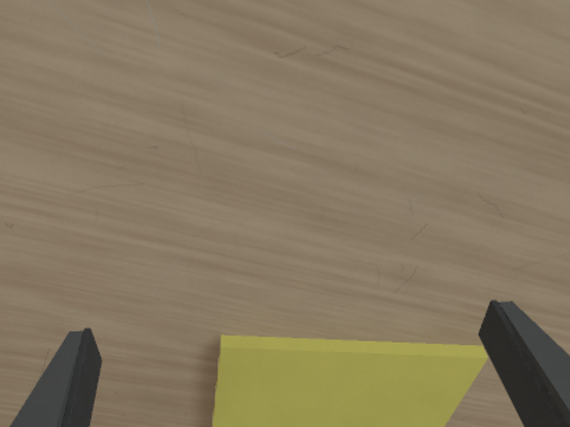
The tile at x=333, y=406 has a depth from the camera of 23.2cm.
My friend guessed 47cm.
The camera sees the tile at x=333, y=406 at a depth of 23.2cm.
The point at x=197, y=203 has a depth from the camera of 16.7cm.
